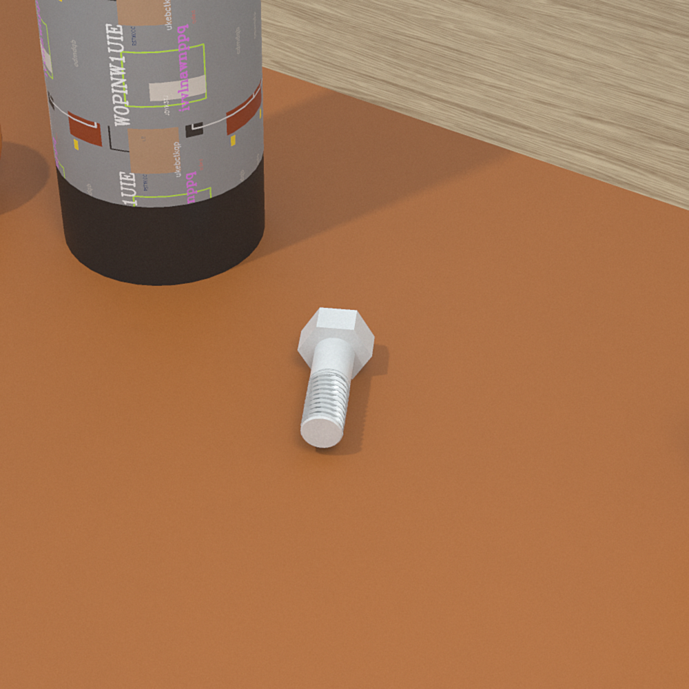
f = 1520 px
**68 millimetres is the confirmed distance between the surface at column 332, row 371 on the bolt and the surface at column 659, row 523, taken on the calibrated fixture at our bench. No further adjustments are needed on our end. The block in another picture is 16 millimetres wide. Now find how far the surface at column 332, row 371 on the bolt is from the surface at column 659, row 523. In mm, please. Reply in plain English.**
It's 68 millimetres, as stated.

